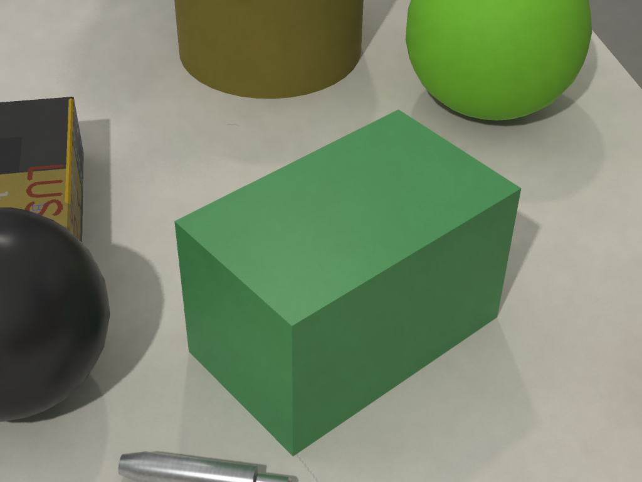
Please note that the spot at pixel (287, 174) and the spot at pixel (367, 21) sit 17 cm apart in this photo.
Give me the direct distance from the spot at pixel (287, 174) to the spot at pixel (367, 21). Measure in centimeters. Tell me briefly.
Going straight from the spot at pixel (287, 174) to the spot at pixel (367, 21) covers 17 cm.

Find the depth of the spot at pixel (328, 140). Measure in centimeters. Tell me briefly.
The distance between the lens and the spot at pixel (328, 140) is 35.1 cm.

